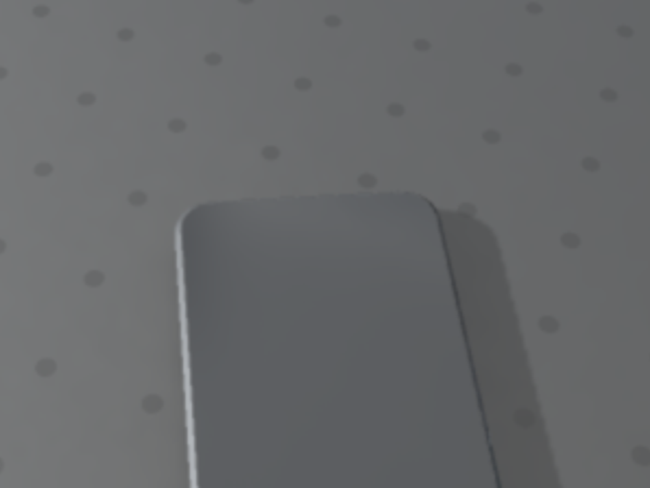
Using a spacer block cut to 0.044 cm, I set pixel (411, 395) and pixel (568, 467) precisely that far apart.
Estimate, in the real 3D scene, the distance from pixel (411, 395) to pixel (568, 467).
About 0.044 m, going by the photo. Is 0.044 cm a typo?
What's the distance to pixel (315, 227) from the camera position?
0.335 m
